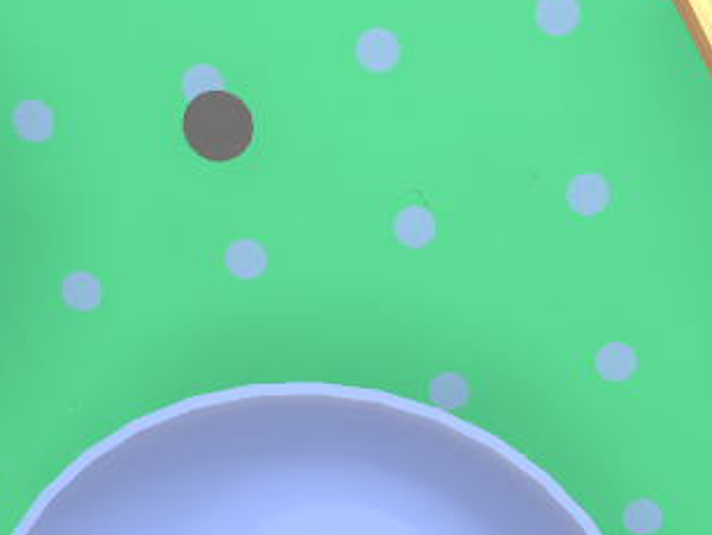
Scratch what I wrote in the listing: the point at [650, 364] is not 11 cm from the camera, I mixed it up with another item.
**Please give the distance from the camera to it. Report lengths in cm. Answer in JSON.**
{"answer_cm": 32.3}

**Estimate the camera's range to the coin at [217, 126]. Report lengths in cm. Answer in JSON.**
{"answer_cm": 32.3}

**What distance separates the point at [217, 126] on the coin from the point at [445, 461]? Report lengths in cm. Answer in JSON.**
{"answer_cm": 11.1}

